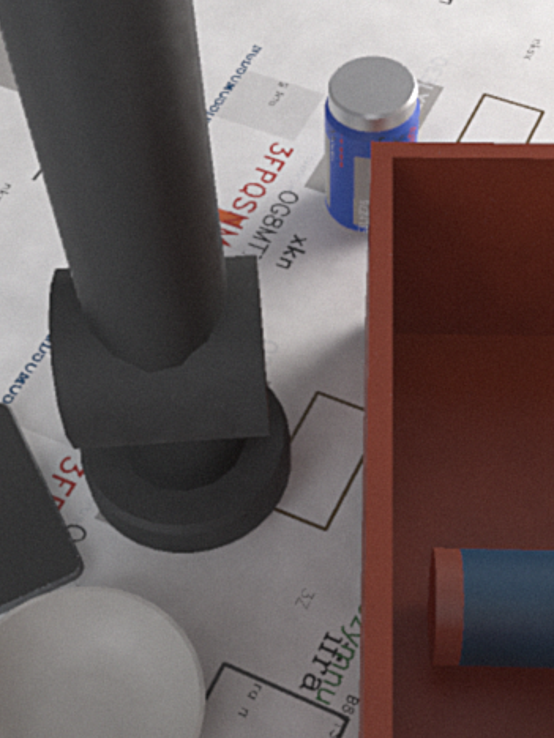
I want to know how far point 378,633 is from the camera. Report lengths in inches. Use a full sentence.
The camera is separated from point 378,633 by 20.2 inches.
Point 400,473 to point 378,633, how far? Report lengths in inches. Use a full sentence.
The direct distance between point 400,473 and point 378,633 works out to 9.8 inches.
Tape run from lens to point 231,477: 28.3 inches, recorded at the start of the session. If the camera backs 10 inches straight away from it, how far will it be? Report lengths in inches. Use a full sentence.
That would be 38.3 inches.
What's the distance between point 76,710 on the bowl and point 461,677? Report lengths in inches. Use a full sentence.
From point 76,710 on the bowl to point 461,677 it is 9.1 inches.
